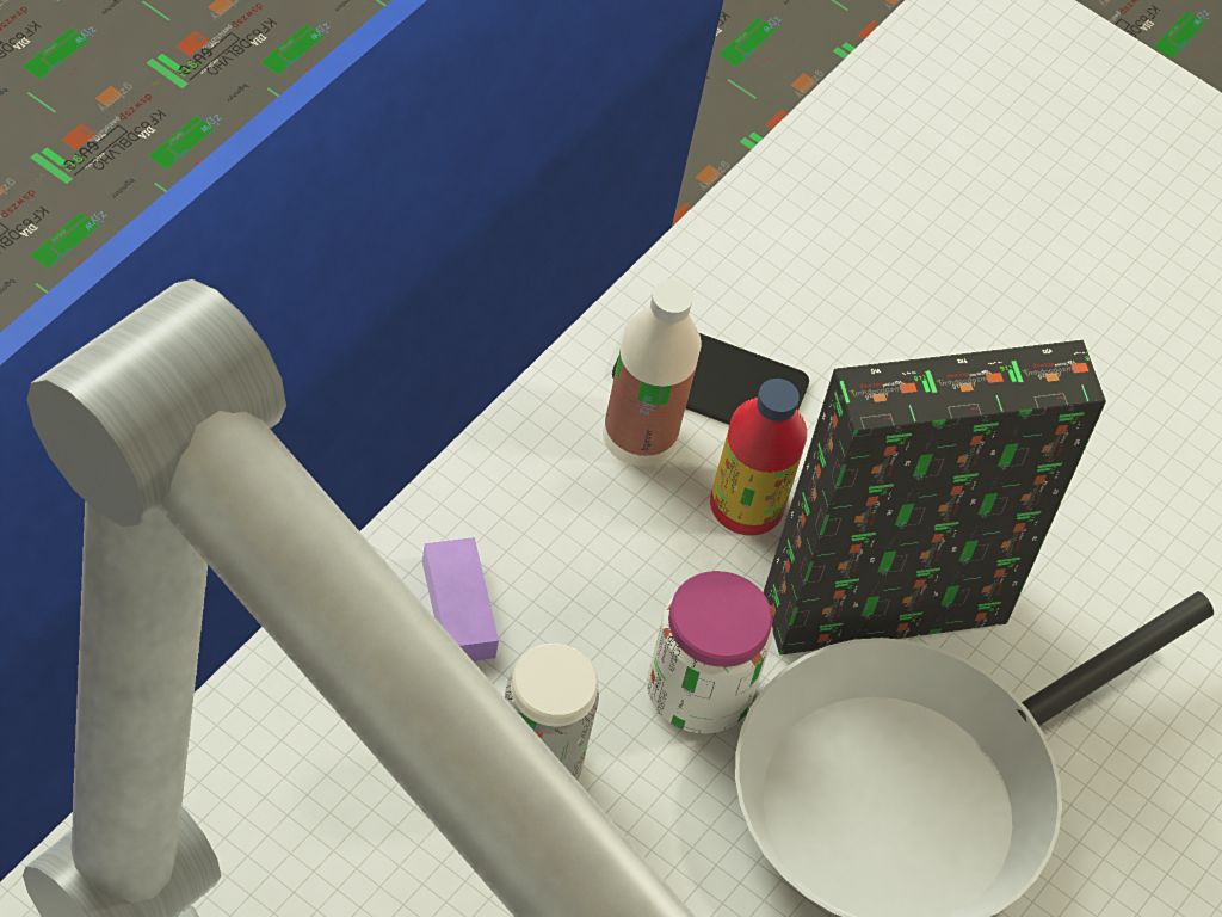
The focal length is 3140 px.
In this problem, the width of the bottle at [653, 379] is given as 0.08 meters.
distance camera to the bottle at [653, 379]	3.27 meters
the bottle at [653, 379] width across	0.08 meters
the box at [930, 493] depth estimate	3.08 meters
